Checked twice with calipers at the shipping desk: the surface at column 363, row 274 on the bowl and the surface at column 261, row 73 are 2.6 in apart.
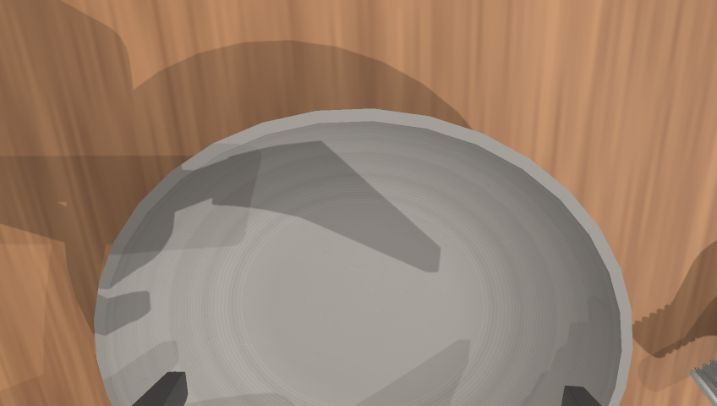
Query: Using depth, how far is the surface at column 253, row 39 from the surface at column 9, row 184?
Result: ~3.5 in.
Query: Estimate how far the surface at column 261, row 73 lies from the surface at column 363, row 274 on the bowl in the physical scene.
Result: 2.6 in.
